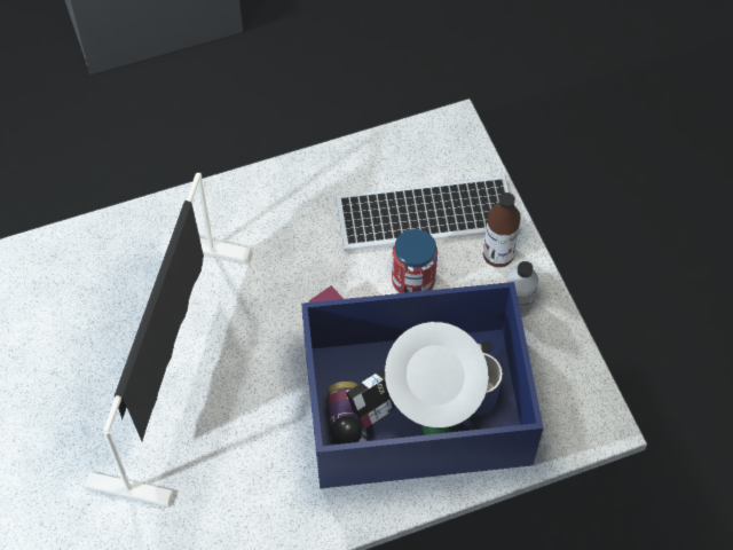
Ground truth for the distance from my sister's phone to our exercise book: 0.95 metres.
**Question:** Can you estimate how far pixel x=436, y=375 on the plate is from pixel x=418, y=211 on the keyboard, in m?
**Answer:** Somewhere around 0.44 metres.

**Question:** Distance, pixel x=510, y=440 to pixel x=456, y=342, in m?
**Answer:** approx 0.21 metres

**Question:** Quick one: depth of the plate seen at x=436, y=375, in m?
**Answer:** I'd estimate 2.55 metres.

